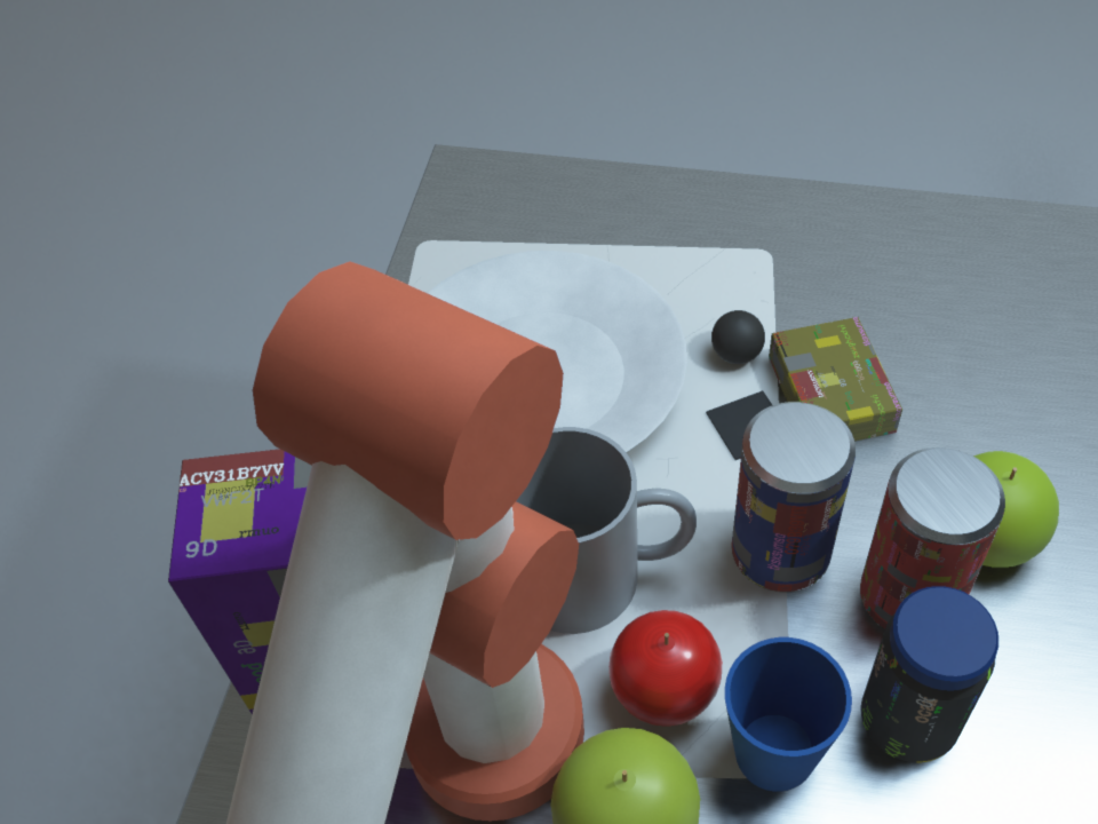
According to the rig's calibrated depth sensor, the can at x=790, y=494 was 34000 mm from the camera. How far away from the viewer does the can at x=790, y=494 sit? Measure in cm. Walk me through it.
34000 mm can't be right, so I'll go by the picture.
Actual size ≈ 6.2 cm
Edge pixels: (738, 486), (842, 507)
Apparent size = √((842 - 738)² + (507 - 486)²) = 106 px
Focal length ≈ 1190 px
Distance from the camera = focal length · actual size / apparent size = 1190 · 6.2 / 106 = 69.6 cm
